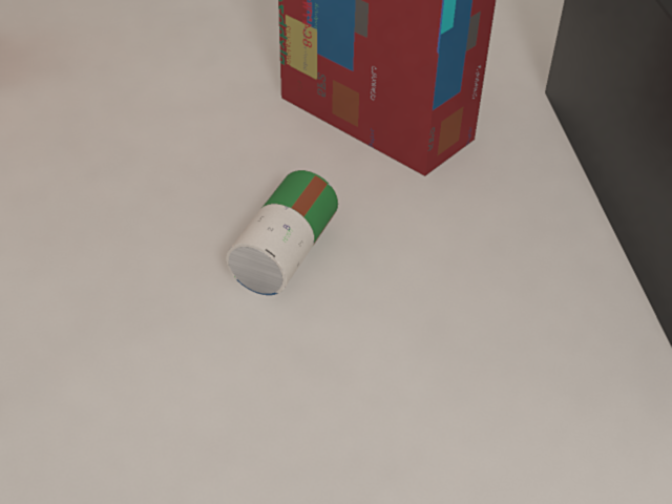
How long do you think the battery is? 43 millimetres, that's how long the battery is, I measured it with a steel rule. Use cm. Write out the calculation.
Physical size = 4.3 cm, as given
No estimate is needed, so the answer is 4.3 cm.
